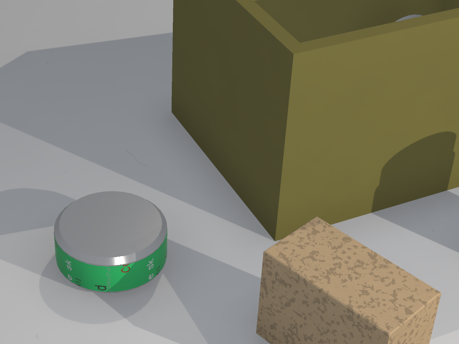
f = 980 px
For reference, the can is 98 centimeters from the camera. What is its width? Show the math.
Depth = 98.0 cm, as given
Edge pixels: (54, 242), (167, 242)
Size in the image = 167 - 54 = 113 px
Actual size = depth * size in the image / focal length = 98.0 * 113 / 980 = 11.3 cm
